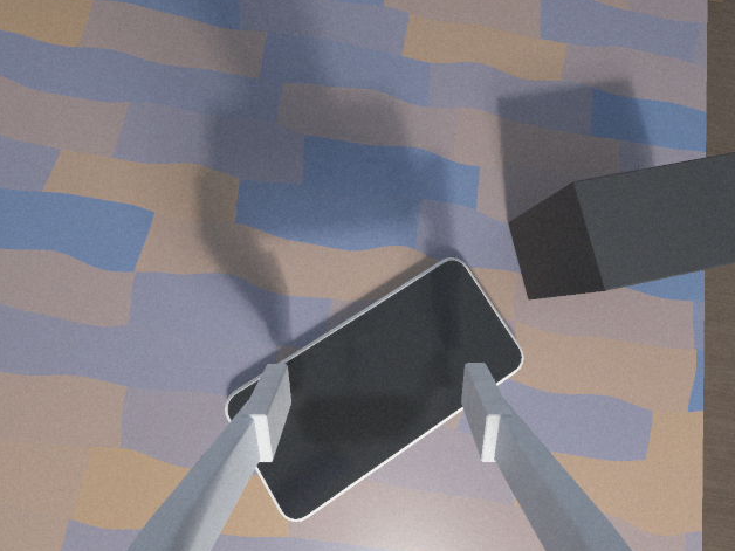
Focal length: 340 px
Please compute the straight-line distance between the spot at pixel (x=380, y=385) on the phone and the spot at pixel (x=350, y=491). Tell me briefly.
I'd say 6.1cm.
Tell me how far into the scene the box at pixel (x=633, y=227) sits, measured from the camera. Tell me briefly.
Approximately 14.8cm.
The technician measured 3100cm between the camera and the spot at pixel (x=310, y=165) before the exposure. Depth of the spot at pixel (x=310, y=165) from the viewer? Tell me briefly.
About 21.4cm, going by the photo. Is 3100cm a typo?
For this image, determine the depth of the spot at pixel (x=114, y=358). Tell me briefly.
The depth is 19.3cm.
